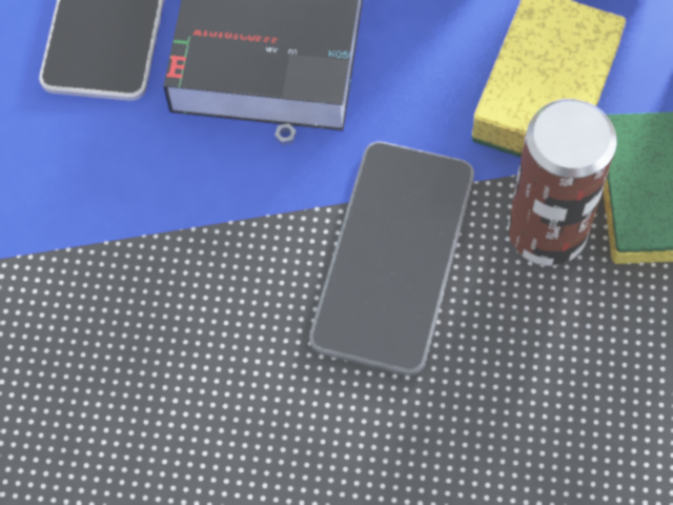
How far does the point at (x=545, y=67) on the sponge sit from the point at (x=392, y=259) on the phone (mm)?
169 millimeters
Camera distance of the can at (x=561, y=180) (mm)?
869 millimeters
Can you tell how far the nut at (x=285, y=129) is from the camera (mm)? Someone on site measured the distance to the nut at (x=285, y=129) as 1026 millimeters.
1026 millimeters
